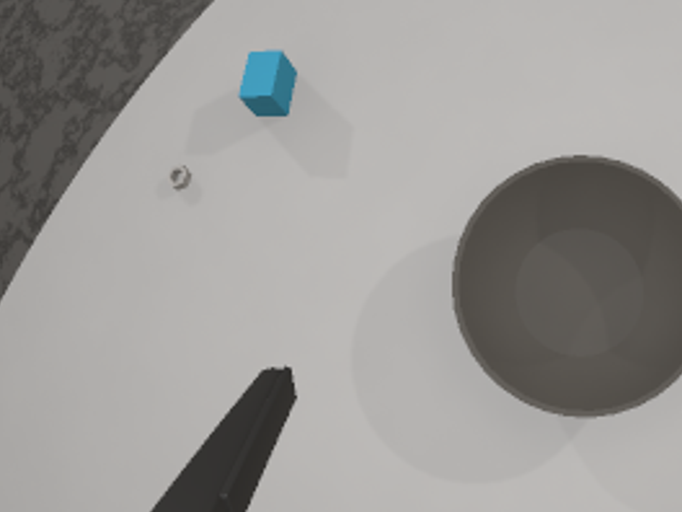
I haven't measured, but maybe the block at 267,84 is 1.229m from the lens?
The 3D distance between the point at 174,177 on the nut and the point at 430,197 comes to 0.16m.
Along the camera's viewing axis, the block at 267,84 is 0.322m out.
